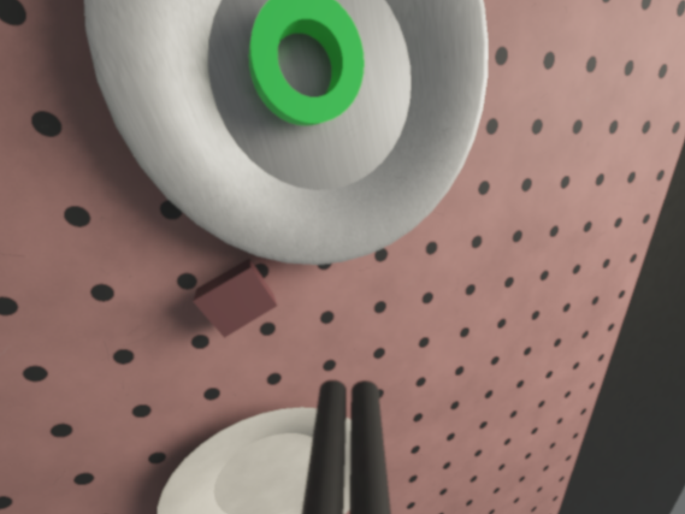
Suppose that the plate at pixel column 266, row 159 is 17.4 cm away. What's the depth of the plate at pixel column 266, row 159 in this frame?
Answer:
17.4 cm.
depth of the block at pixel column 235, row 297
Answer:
17.7 cm.
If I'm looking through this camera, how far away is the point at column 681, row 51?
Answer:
25.6 cm.
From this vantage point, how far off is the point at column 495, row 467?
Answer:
36.1 cm.
